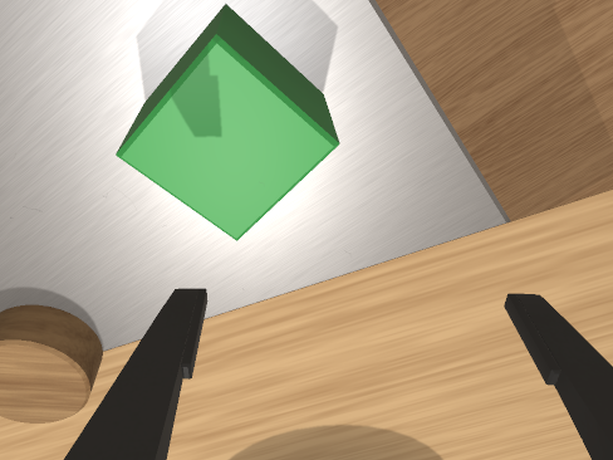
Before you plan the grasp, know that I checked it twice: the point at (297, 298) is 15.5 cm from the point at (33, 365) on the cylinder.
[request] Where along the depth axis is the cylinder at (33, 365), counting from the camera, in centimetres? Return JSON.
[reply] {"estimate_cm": 28.1}
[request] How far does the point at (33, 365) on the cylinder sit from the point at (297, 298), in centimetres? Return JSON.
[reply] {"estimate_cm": 15.5}
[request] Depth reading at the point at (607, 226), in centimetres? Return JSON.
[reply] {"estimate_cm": 29.8}
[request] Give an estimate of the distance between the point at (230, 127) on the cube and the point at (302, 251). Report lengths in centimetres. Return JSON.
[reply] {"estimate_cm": 12.3}
